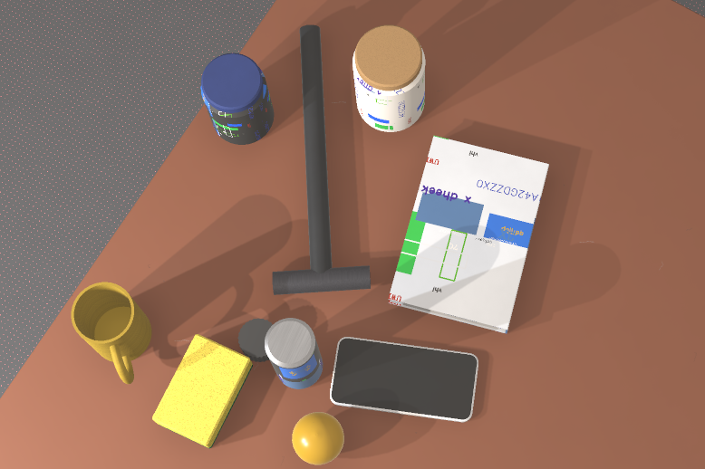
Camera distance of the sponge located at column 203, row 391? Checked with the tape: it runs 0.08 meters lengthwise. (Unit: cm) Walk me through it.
Real span = 8.0 cm (from the question)
Edge pixels: (180, 435), (224, 347)
Span in the image = √((224 − 180)² + (435 − 347)²) = 98 px
Focal length ≈ 1440 px
Depth = focal length × real span ÷ span in the image = 1440 × 8.0 ÷ 98 = 117.6 cm
